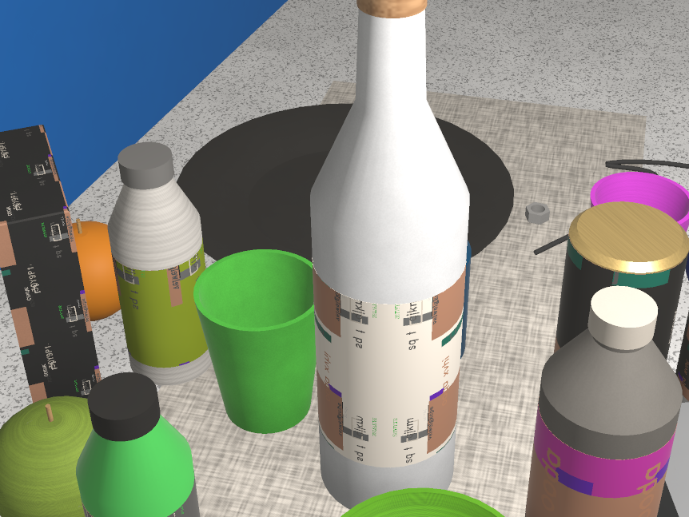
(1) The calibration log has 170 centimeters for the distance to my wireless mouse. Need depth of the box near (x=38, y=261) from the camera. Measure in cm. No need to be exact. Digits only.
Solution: 57
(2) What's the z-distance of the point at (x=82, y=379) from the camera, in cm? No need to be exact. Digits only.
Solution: 63
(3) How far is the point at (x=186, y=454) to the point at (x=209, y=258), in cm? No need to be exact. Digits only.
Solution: 30
